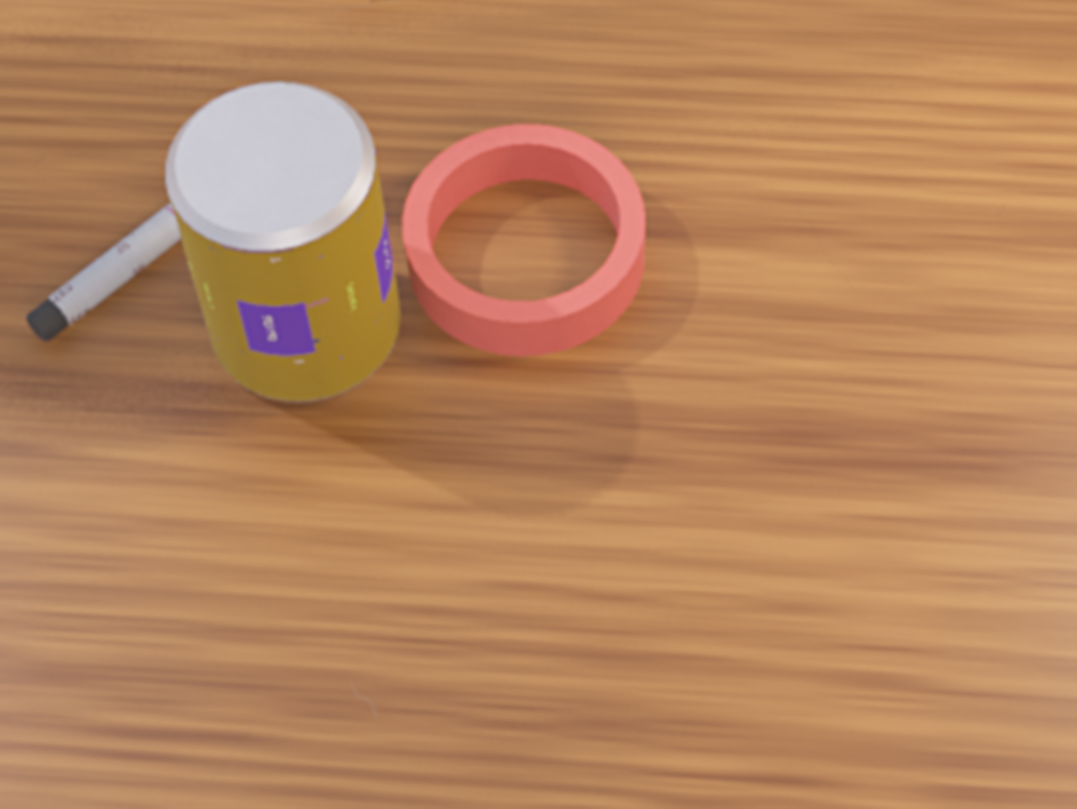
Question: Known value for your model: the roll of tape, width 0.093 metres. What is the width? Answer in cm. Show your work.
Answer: Real span = 9.3 cm (from the question)
No estimate is needed, so the answer is 9.3 cm.
